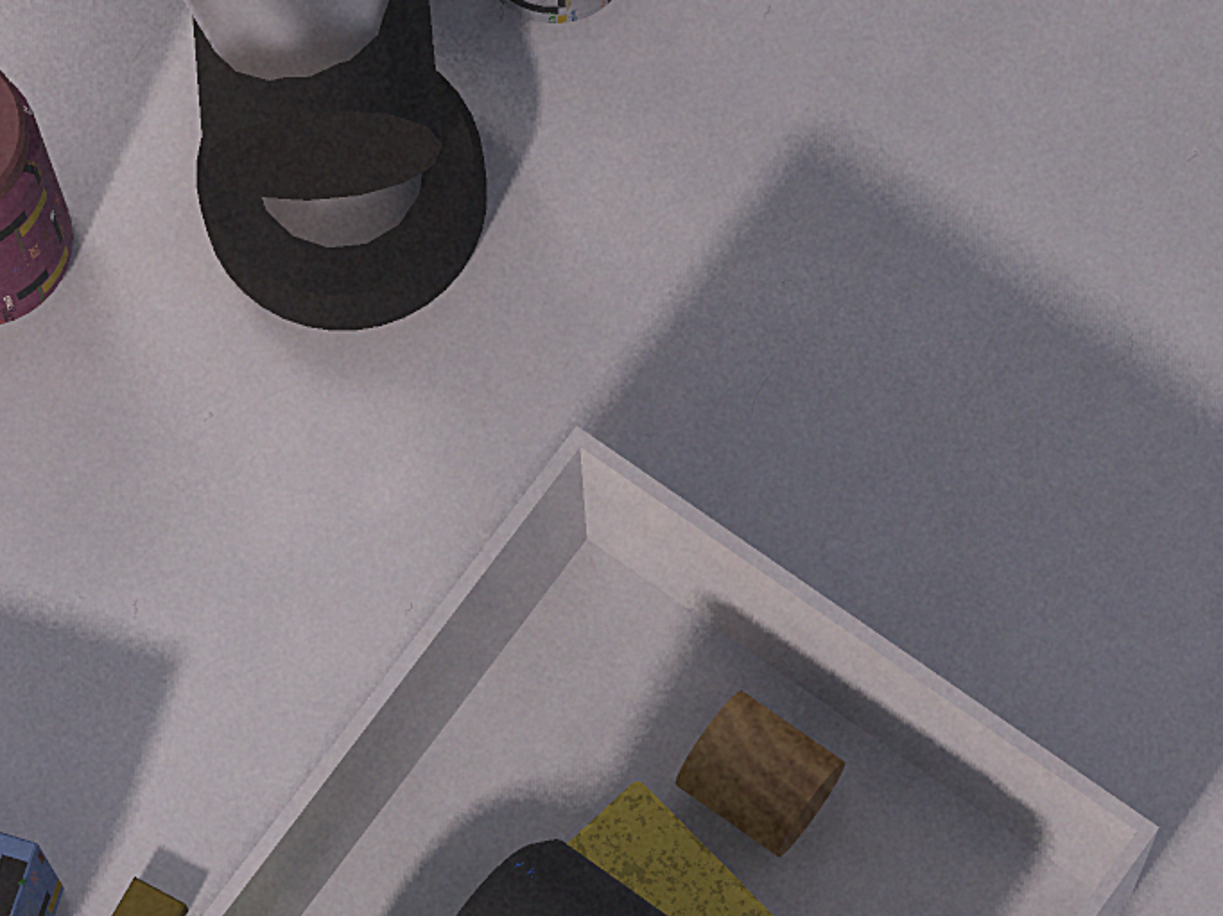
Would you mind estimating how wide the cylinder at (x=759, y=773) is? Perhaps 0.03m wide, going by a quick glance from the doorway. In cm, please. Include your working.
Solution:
Depth ≈ 178.8 cm
Endpoints: (702, 733), (817, 813)
Size in pixels = √((817 - 702)² + (813 - 733)²) = 140 px
Focal length ≈ 4740 px
True size = depth · size in pixels / focal length = 178.8 · 140 / 4740 = 5.3 cm
